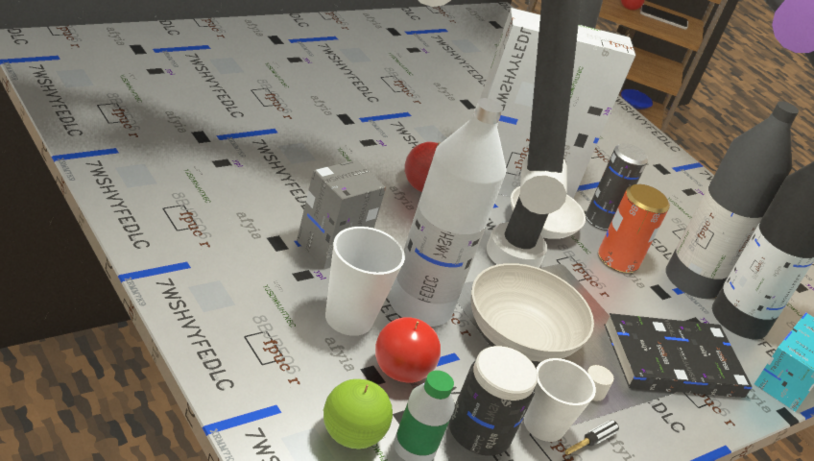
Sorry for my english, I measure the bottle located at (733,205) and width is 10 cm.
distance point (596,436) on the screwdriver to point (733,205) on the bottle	49 cm
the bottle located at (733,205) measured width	10 cm
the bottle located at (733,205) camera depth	168 cm
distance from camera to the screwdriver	144 cm
